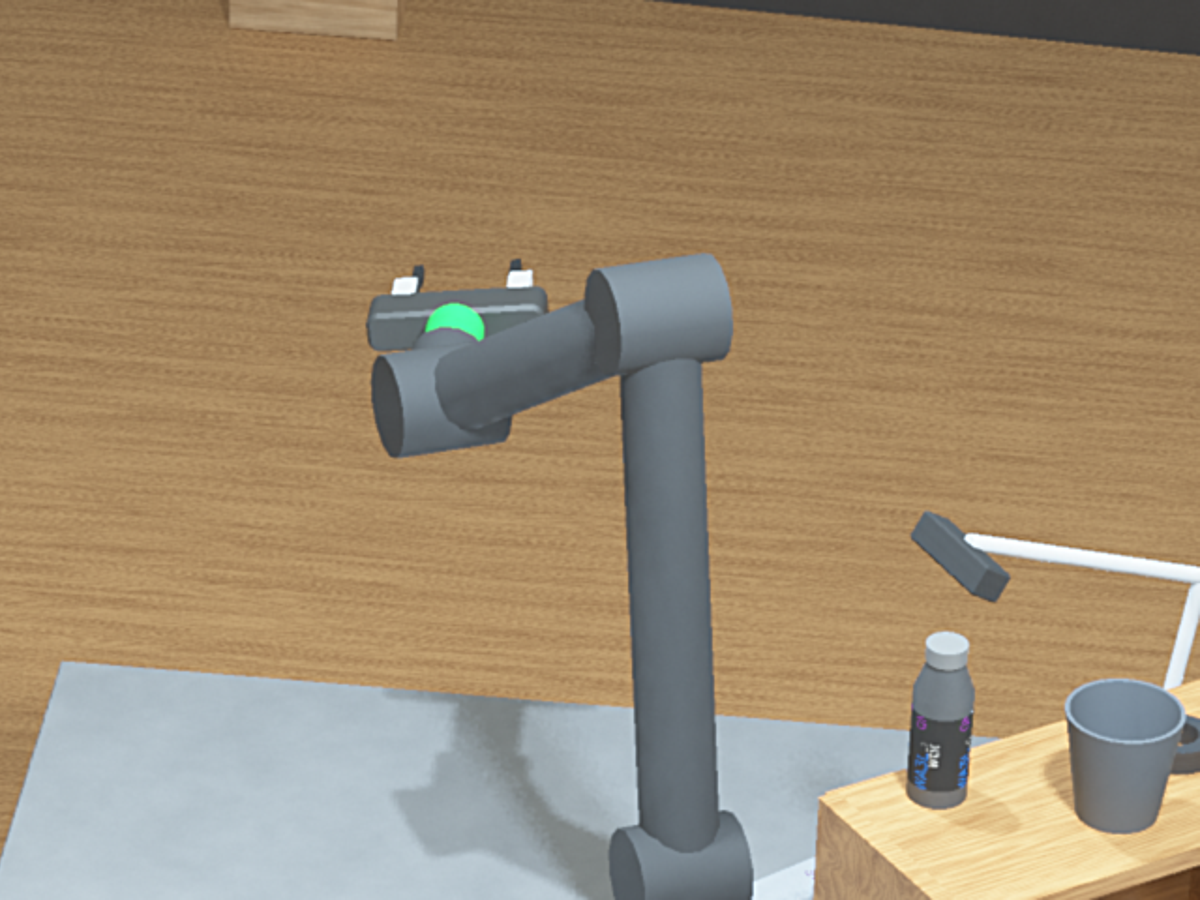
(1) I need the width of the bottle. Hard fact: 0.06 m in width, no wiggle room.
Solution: 0.06 m
